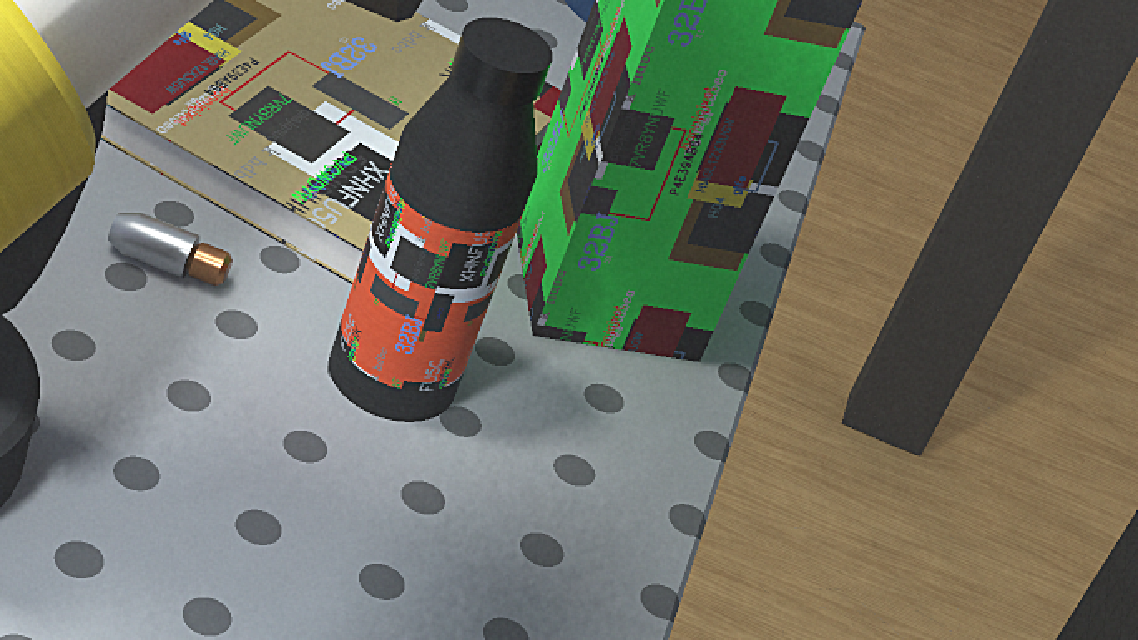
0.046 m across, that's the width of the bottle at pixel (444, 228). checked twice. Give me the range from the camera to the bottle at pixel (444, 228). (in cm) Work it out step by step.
Actual size ~ 4.6 cm (as stated)
Edge pixels: (380, 197), (512, 241)
Apparent size = sqrt((512 - 380)**2 + (241 - 197)**2) = 139 px
Focal length ~ 2280 px
Depth = focal length * actual size / apparent size = 2280 * 4.6 / 139 = 75.5 cm
